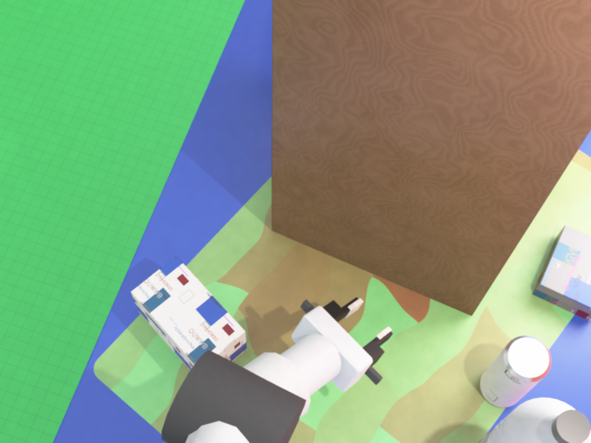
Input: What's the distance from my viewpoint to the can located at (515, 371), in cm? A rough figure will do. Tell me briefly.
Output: Roughly 100 centimeters from the viewpoint.
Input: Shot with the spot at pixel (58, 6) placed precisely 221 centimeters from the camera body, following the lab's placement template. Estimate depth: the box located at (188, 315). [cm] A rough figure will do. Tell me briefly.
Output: It's 103 centimeters away.
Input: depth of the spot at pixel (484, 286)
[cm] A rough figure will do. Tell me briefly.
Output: The camera is 103 centimeters from the spot at pixel (484, 286).
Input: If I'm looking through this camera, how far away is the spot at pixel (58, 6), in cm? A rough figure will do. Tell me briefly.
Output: Based on your figure, 221 centimeters.
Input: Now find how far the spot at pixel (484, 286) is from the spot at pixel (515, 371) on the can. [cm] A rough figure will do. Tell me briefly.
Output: I get 11 centimeters.
